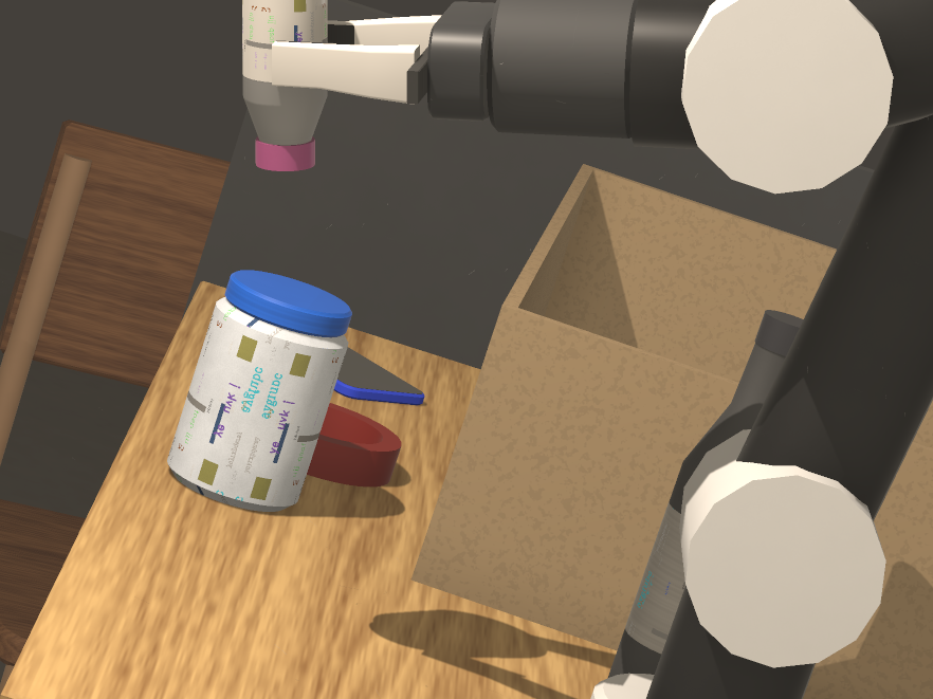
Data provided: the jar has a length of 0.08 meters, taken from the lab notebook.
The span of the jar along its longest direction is 0.08 meters.
